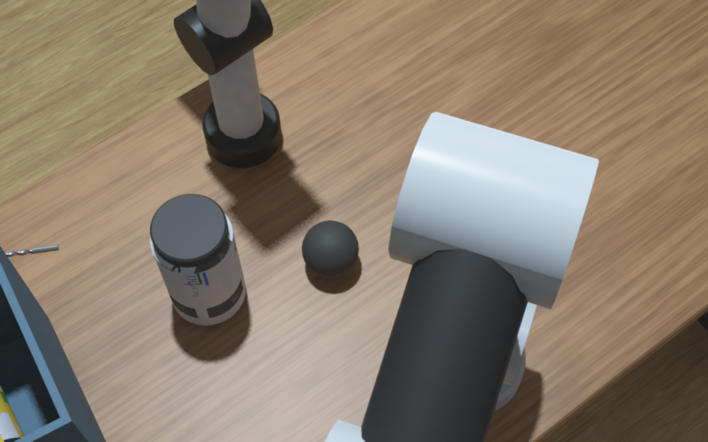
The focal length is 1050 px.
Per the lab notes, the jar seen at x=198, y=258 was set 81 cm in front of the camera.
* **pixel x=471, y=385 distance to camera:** 43 cm
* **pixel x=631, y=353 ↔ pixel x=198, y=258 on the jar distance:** 38 cm
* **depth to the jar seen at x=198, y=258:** 81 cm
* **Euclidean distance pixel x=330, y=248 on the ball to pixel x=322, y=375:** 11 cm
